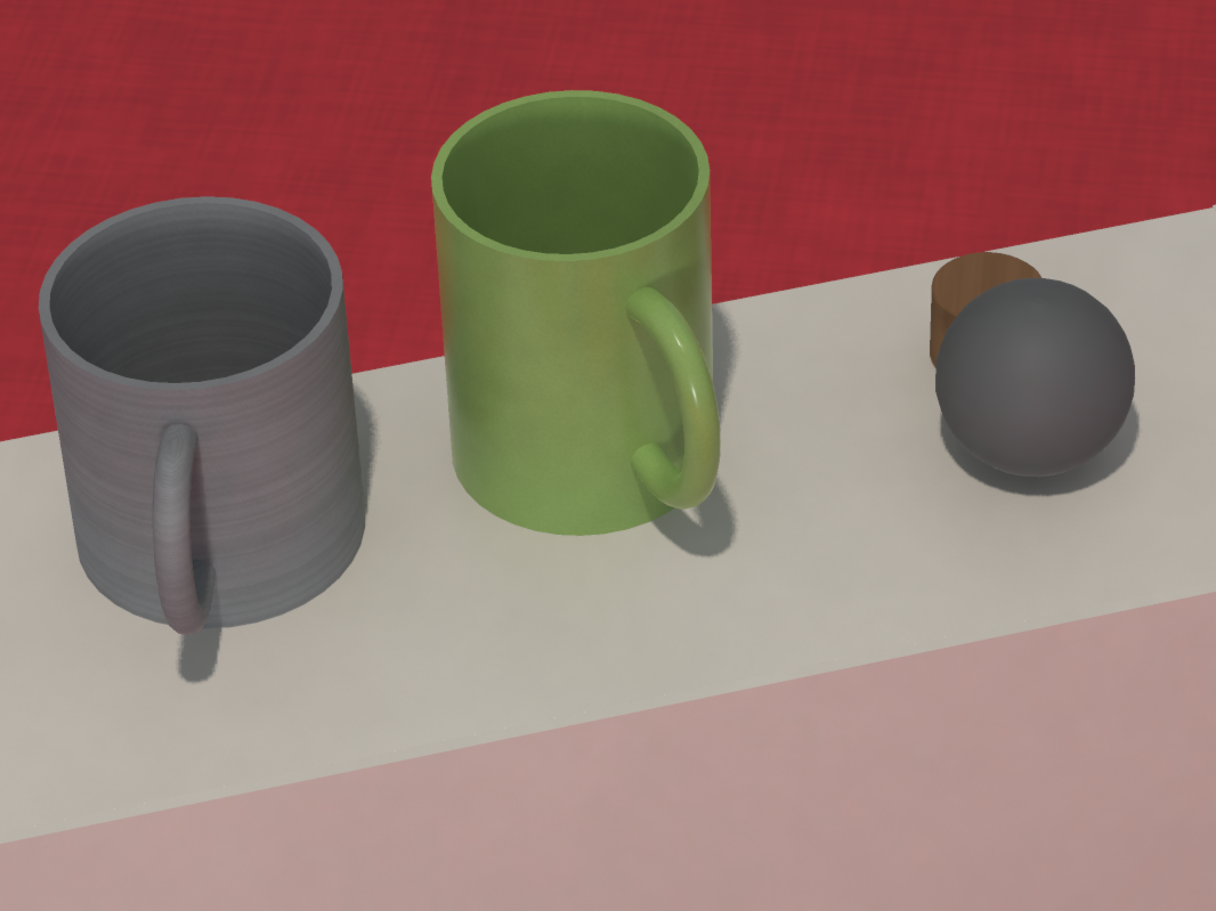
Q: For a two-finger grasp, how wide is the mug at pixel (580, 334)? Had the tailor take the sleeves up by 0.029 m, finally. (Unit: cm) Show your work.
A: Depth ≈ 112.4 cm
Endpoints: (441, 322), (711, 303)
Span in pixels = √((711 − 441)² + (322 − 303)²) = 271 px
Focal length ≈ 4010 px
Real span = depth × span in pixels / focal length = 112.4 × 271 / 4010 = 7.6 cm
